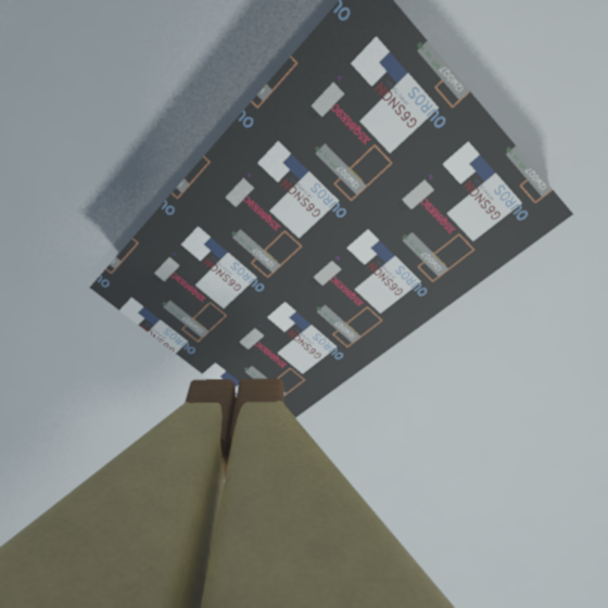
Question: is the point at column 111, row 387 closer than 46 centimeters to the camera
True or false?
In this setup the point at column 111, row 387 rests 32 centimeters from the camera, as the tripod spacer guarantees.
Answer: True

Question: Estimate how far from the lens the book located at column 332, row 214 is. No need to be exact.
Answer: About 22 centimeters

